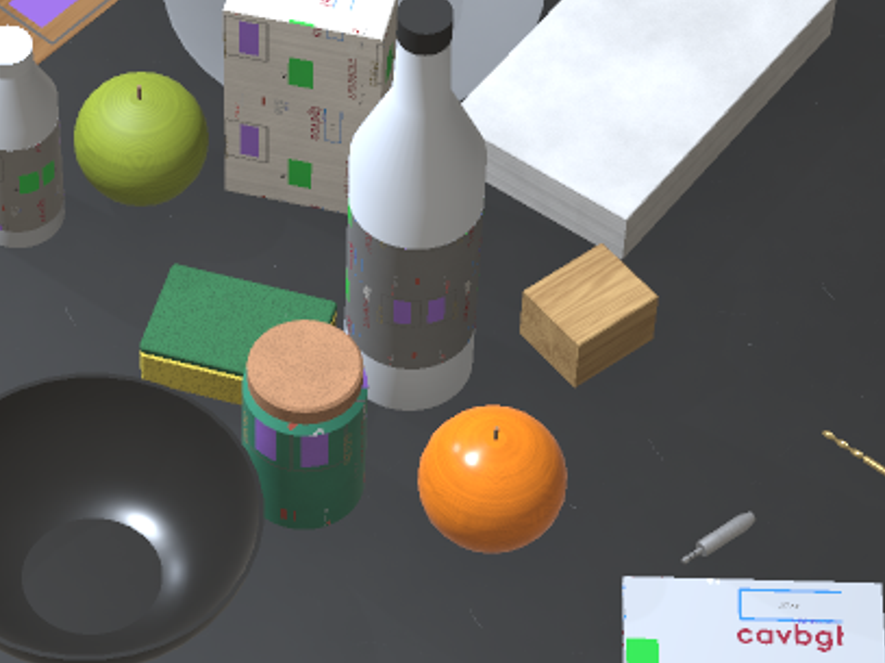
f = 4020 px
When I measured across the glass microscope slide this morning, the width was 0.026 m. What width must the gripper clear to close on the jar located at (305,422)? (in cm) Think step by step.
Distance from the camera ~ 224.4 cm
Edge pixels: (242, 424), (366, 424)
Span in the image = 366 - 242 = 124 px
Real span = distance from the camera * span in the image / focal length = 224.4 * 124 / 4020 = 6.9 cm
